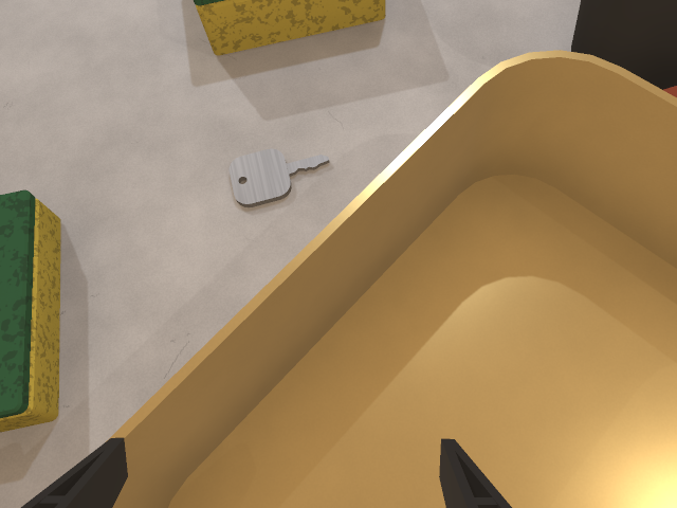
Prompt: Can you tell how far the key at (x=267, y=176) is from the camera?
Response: 26 centimeters

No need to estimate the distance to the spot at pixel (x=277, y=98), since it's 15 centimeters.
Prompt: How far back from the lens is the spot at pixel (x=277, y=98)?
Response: 15 centimeters

